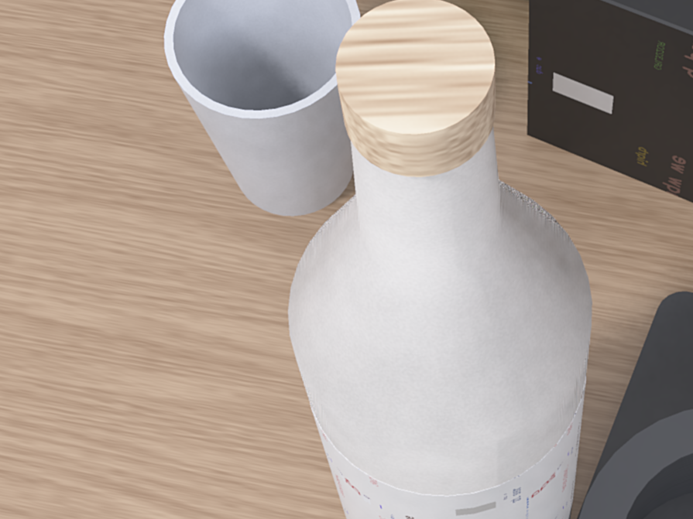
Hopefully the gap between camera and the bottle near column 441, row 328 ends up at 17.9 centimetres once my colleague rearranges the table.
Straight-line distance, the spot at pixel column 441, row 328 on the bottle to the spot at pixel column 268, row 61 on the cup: 27.6 centimetres.
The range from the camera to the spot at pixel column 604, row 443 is 59.6 centimetres.
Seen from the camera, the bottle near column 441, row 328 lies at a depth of 37.7 centimetres.
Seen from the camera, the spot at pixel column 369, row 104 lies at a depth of 31.3 centimetres.
